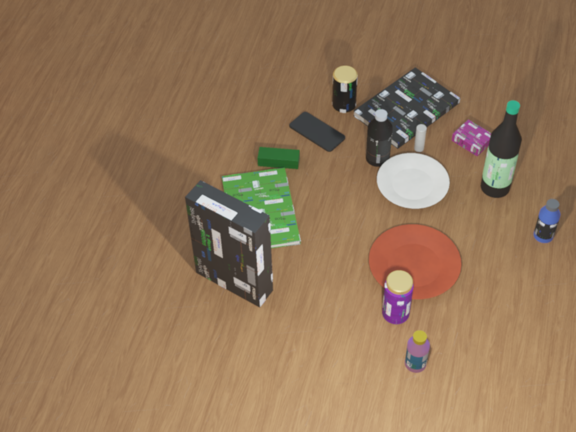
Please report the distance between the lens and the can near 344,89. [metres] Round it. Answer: 2.8
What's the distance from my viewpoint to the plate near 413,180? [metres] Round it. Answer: 2.7
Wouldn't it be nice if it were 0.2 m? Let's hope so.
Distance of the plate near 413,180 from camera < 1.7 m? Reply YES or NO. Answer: NO
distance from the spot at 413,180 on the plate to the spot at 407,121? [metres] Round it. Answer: 0.2
